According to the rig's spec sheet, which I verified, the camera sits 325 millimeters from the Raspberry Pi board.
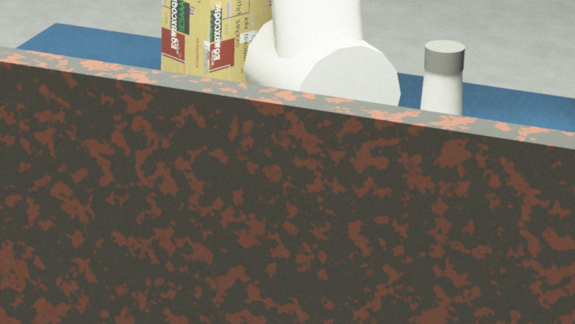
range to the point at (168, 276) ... 1031 millimeters.
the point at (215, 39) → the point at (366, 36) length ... 2503 millimeters.
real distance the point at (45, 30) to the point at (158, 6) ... 2174 millimeters.
